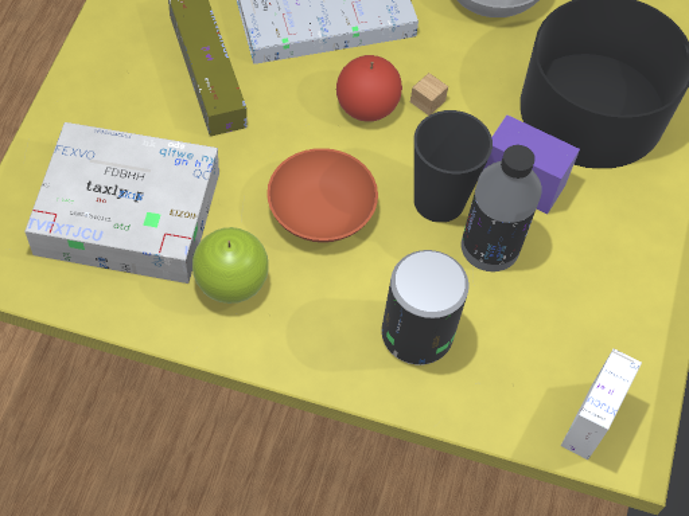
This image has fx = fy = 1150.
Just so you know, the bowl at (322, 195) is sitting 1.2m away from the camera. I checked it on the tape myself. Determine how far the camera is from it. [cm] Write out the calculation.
Depth: about 120.0 cm, as given
There's nothing to calculate: the depth is 120.0 cm.
